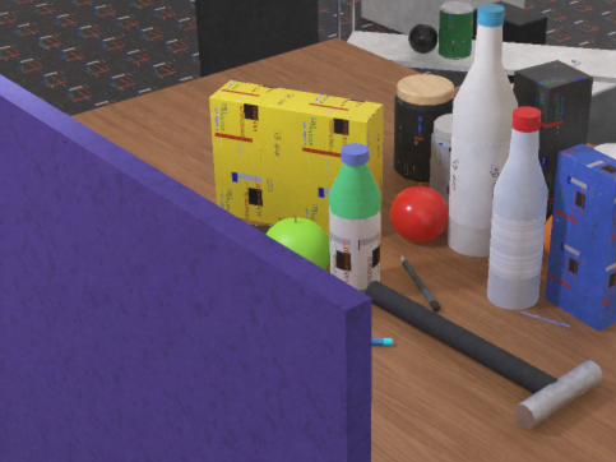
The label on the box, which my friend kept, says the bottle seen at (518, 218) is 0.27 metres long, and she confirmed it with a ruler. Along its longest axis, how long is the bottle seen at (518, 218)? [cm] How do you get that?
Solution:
Real span ≈ 27.0 cm (your figure)
So the length is 27.0 cm.
